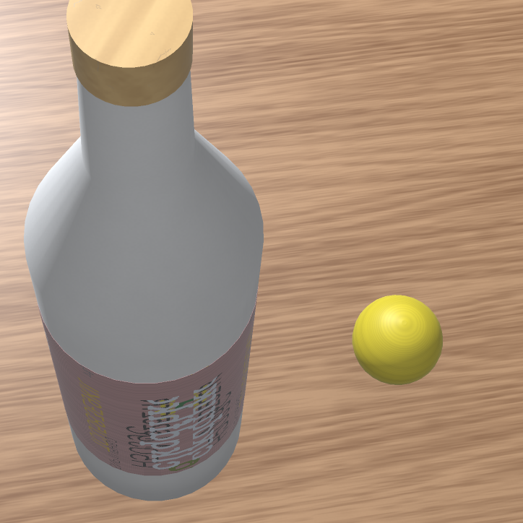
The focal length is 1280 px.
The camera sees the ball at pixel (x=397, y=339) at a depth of 55 cm.
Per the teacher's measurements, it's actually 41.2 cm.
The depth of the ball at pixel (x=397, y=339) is 41.2 cm.
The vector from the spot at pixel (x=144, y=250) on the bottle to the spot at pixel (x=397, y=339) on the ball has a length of 16 cm.
